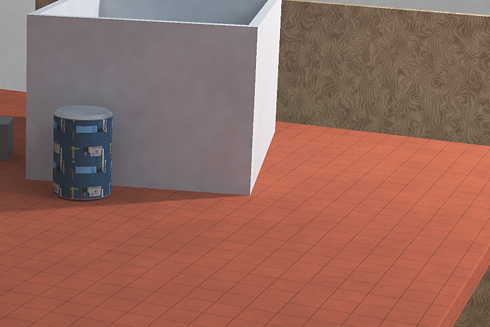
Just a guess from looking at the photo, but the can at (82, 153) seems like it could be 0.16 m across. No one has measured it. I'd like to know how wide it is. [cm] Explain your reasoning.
Depth ≈ 159.7 cm
Edges: (53, 152), (111, 153)
Apparent span = √((111 - 53)² + (153 - 152)²) = 58 px
Focal length ≈ 1270 px
Physical span = depth × apparent span / focal length = 159.7 × 58 / 1270 = 7.3 cm
